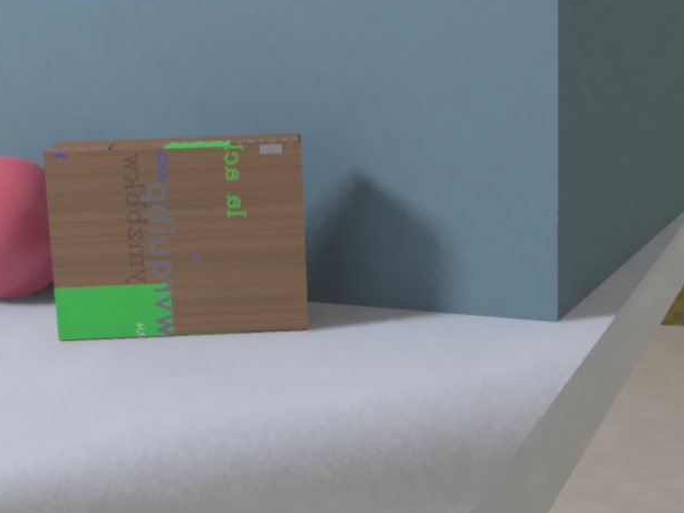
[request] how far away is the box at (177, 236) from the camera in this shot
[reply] 43.7 cm.
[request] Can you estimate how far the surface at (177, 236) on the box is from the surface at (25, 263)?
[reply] 8.4 cm.
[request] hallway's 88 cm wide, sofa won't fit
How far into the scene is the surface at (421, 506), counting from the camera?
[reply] 29.2 cm.
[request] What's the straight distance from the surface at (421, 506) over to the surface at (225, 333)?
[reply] 16.8 cm.
